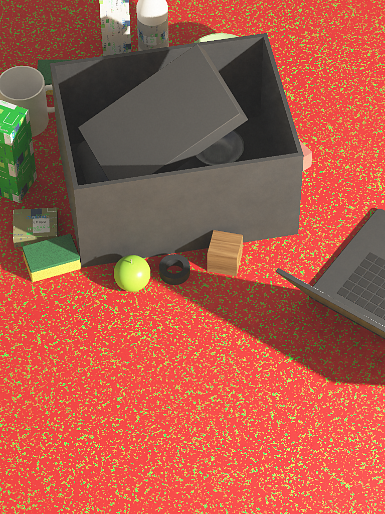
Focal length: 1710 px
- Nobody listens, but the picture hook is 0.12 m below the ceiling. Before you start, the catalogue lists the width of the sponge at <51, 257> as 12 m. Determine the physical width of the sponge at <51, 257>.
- That 12 m doesn't fit this picture. I'd estimate 0.07 m.
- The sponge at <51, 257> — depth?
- 3.04 m or so.
